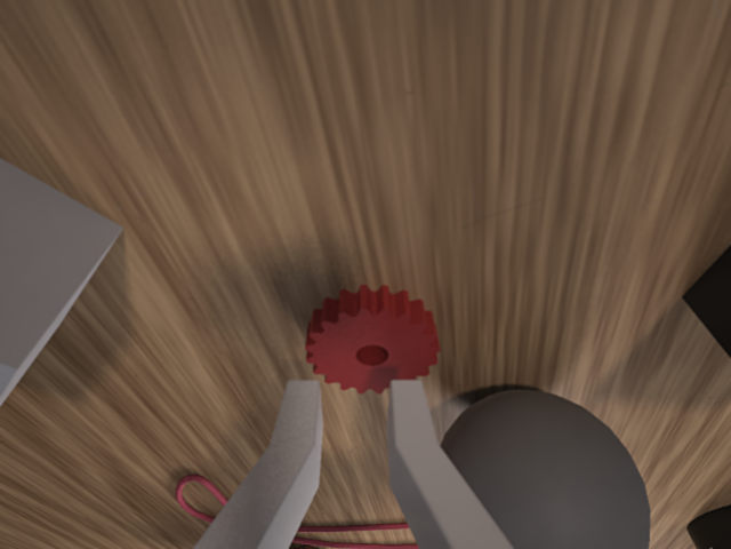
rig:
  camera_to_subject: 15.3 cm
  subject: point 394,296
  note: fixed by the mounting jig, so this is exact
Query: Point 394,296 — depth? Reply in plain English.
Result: Point 394,296 sits 15.3 cm from the camera.
